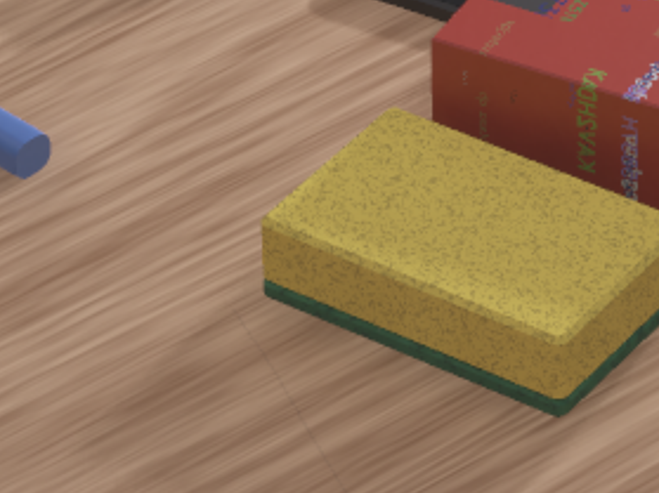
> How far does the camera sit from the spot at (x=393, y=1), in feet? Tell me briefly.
The spot at (x=393, y=1) sits about 6.4 ft away.
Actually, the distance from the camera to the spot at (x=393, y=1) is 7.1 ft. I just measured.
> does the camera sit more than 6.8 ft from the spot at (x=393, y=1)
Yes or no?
yes
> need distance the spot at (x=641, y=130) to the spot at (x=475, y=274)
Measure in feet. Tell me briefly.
0.3 ft
